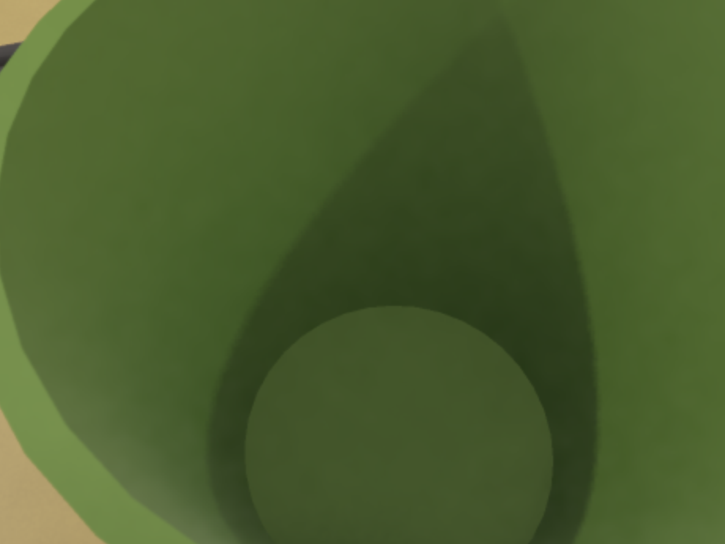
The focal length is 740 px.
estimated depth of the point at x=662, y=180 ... 0.101 metres
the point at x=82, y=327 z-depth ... 0.073 metres
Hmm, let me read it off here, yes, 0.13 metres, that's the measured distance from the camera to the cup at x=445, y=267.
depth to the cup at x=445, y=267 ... 0.13 metres
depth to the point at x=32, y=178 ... 0.064 metres
